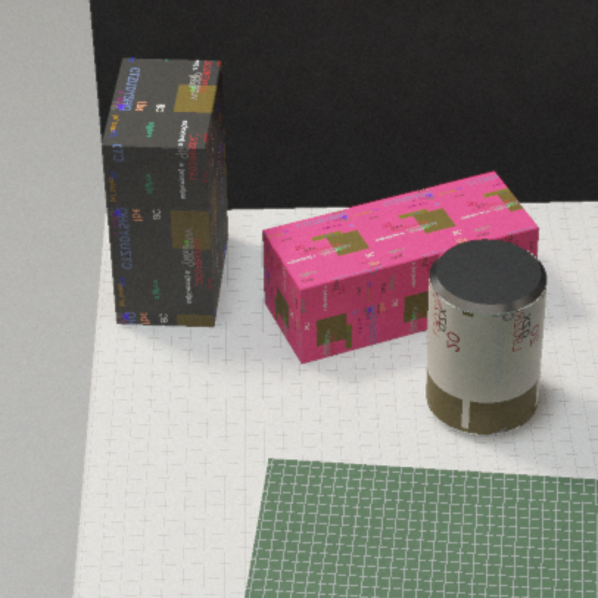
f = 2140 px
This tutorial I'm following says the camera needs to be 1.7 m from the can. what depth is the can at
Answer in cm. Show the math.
True size ~ 12.6 cm
Endpoints: (483, 435), (489, 239)
Size in pixels = sqrt((489 - 483)**2 + (435 - 239)**2) = 196 px
Depth = focal length * true size / size in pixels = 2140 * 12.6 / 196 = 137.6 cm
